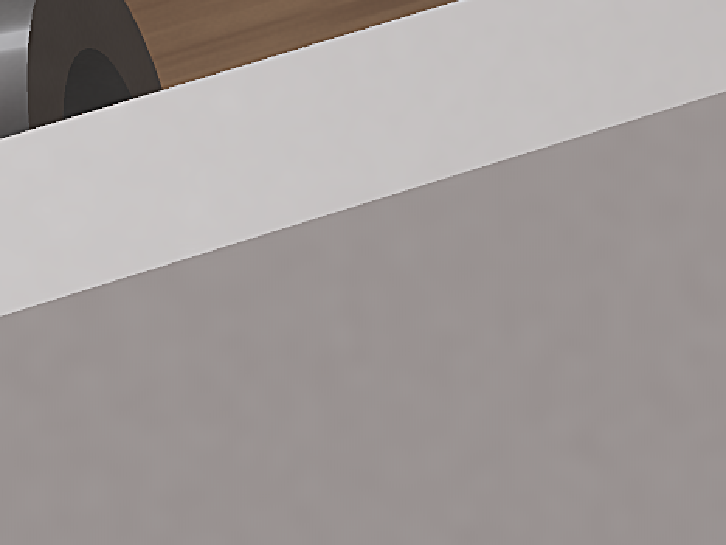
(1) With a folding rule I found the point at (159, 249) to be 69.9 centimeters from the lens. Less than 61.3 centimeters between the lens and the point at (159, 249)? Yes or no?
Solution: No
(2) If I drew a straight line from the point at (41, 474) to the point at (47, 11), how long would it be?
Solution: 18.9 centimeters
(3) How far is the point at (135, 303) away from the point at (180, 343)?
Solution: 1 centimeter
